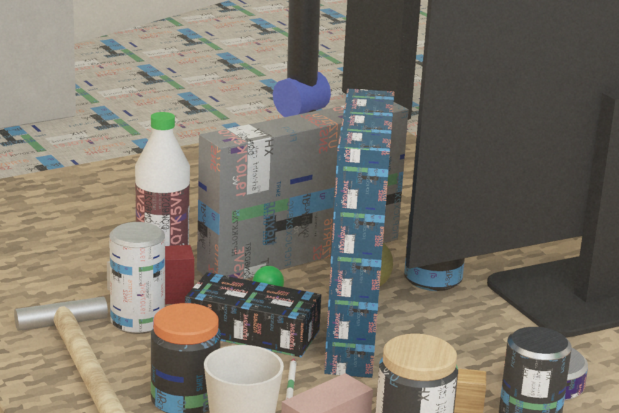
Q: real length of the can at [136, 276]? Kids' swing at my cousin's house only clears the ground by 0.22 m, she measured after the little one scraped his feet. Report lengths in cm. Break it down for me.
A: Depth ≈ 176.0 cm
Opposite edges: (137, 222), (137, 333)
Size in the image = 333 - 222 = 111 px
Focal length ≈ 1470 px
True size = depth × size in the image / focal length = 176.0 × 111 / 1470 = 13.3 cm
